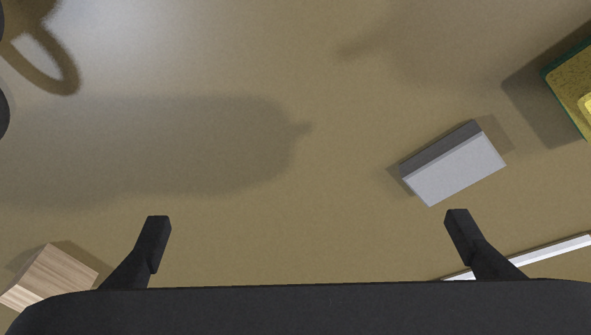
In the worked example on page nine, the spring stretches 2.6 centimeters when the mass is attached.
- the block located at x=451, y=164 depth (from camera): 22.1 centimeters
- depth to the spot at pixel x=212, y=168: 25.1 centimeters
